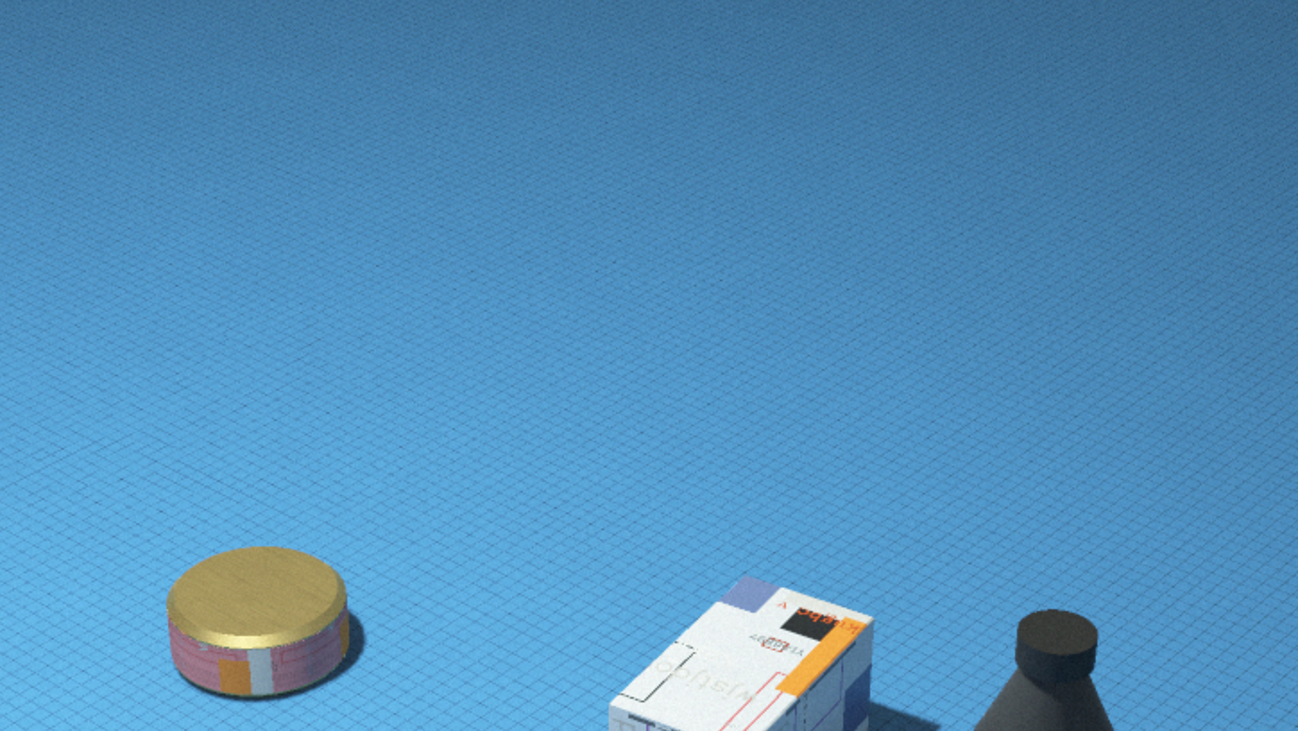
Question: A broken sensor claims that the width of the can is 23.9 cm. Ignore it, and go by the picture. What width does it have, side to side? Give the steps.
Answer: Depth ≈ 131.7 cm
Edges: (169, 622), (348, 622)
Apparent span = 348 - 169 = 179 px
Focal length ≈ 2820 px
True span = depth * apparent span / focal length = 131.7 * 179 / 2820 = 8.4 cm
